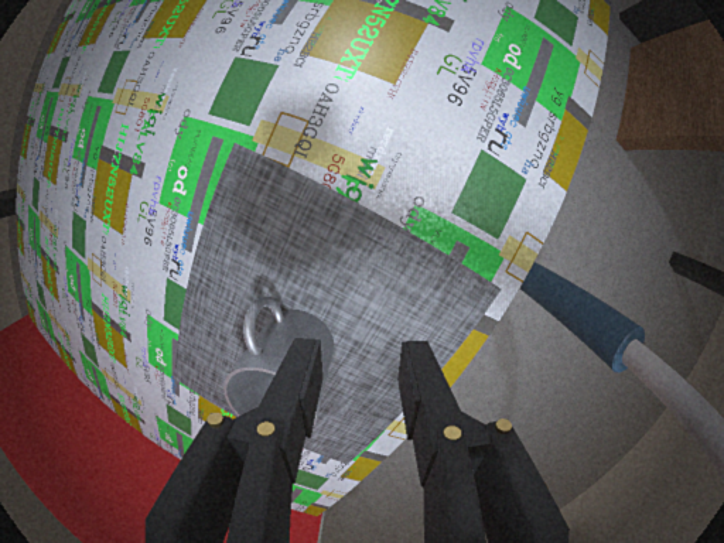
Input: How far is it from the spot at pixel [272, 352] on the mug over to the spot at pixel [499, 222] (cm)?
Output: 25.1cm
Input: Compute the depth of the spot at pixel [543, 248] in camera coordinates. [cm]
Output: 102cm
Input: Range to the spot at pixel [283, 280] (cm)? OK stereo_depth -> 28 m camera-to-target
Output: About 27.8cm, going by the photo. Is 28 m a typo?
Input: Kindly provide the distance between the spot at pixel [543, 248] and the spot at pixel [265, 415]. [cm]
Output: 129.2cm
